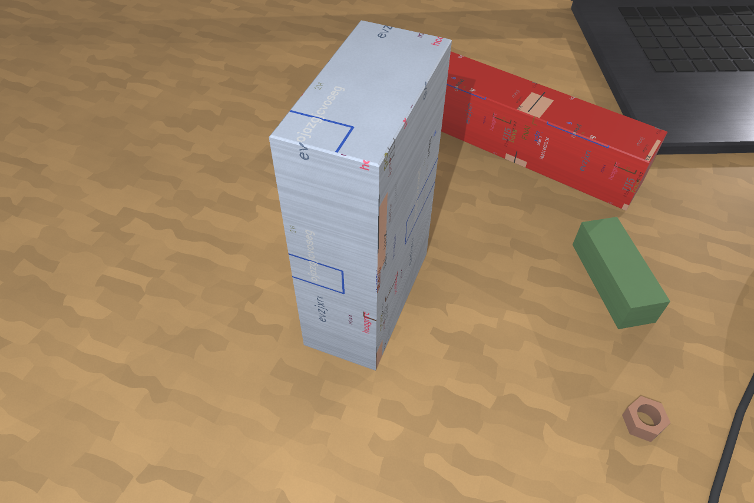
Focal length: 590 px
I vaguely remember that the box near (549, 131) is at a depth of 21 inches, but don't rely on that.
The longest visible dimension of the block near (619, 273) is 3 inches.
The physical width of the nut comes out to 1 inch.
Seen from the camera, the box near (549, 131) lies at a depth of 16 inches.
